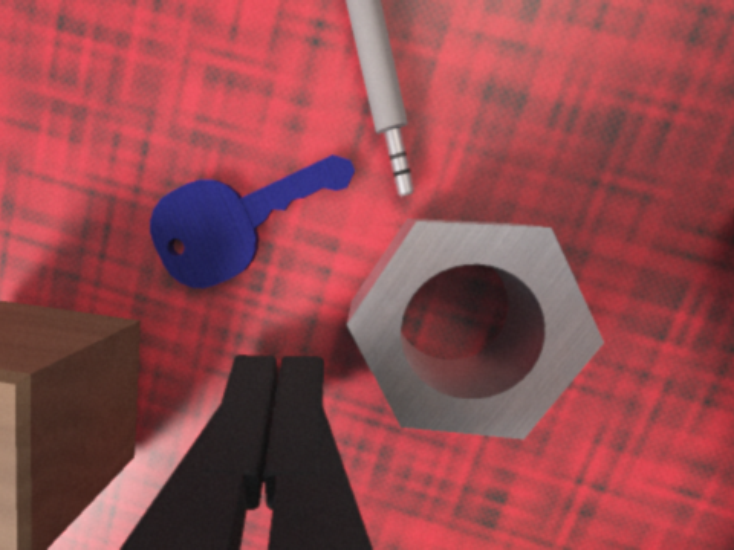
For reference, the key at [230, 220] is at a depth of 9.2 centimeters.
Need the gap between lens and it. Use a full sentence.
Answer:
The depth of the key at [230, 220] is 9.2 centimeters.
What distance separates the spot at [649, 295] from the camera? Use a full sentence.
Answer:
The distance from the camera to the spot at [649, 295] is 9.7 centimeters.
